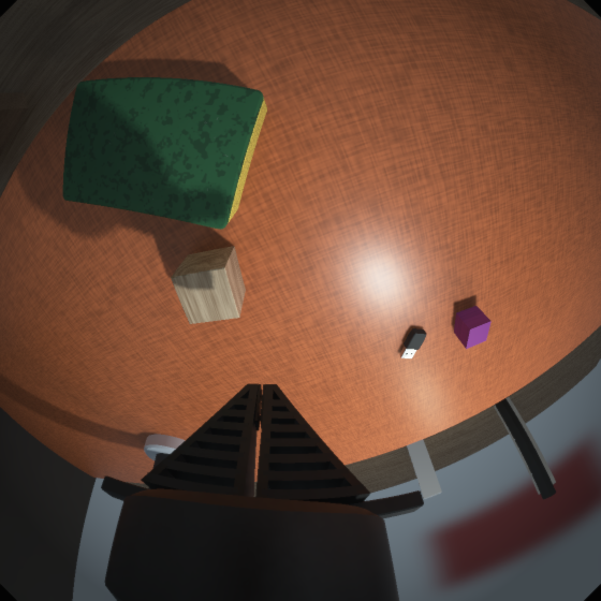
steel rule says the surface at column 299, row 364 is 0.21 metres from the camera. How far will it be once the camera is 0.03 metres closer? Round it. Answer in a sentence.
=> That would be 0.18 metres.
